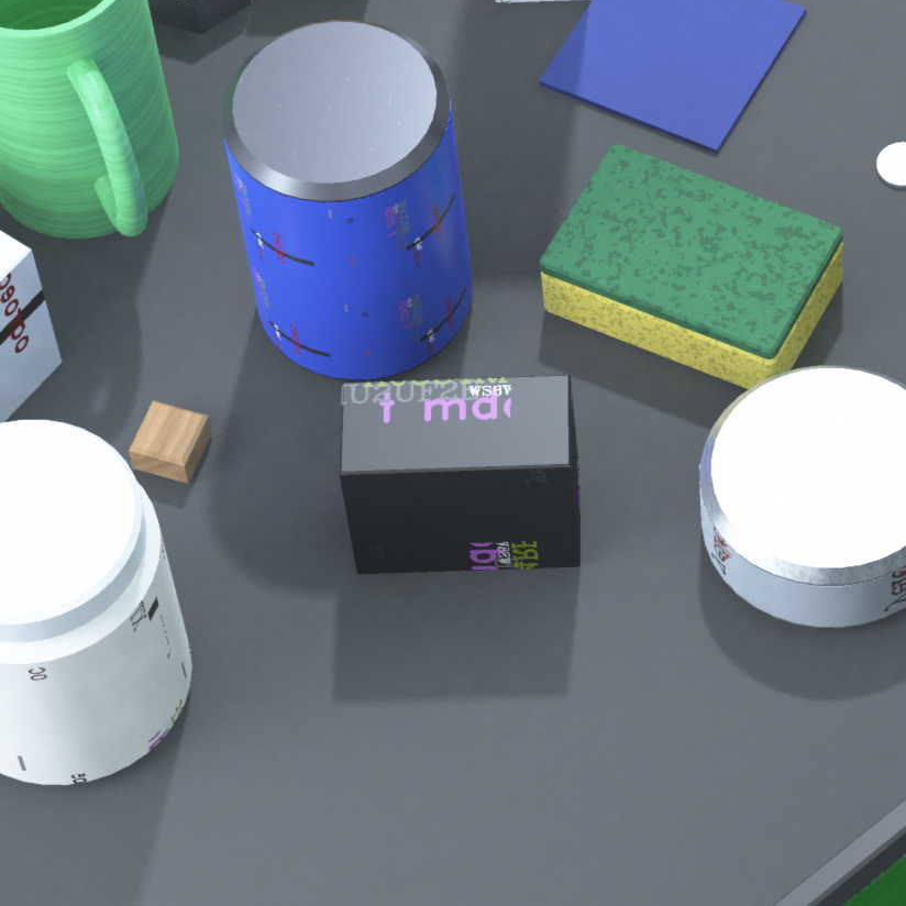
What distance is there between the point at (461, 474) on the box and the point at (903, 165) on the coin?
Approx. 23 centimeters
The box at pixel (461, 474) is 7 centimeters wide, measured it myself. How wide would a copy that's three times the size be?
21 centimeters
